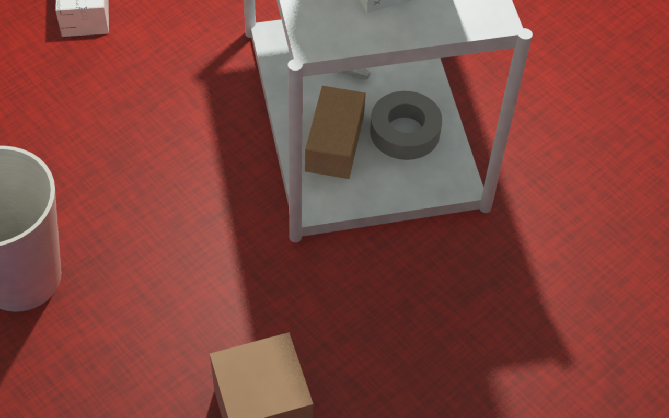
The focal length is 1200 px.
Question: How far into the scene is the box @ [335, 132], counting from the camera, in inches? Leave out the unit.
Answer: 39.4

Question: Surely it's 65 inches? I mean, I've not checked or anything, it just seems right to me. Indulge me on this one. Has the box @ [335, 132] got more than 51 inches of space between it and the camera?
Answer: No

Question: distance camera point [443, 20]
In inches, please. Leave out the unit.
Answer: 33.3

